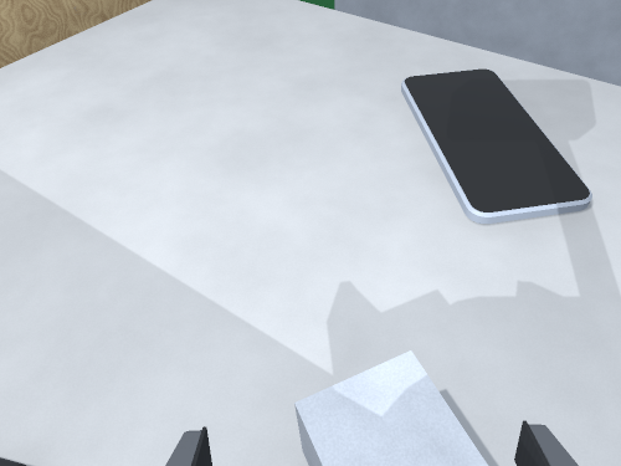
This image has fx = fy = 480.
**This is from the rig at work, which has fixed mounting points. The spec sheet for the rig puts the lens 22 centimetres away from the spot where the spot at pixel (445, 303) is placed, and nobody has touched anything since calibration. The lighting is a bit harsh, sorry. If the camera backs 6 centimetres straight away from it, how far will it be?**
28 centimetres

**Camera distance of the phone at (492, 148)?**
approx. 28.6 centimetres

